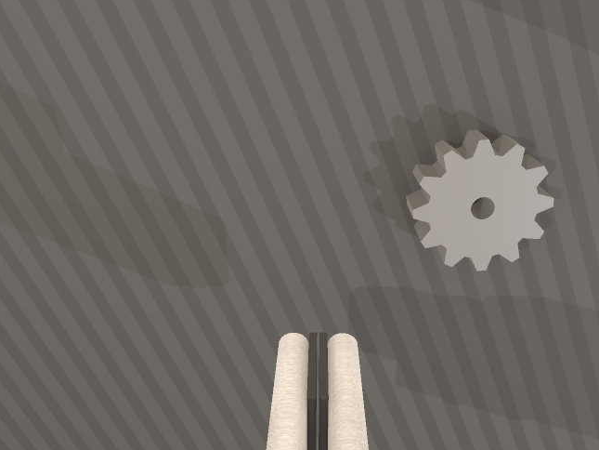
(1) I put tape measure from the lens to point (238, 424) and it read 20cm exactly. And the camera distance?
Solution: 20cm
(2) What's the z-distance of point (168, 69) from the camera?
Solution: about 15.5cm
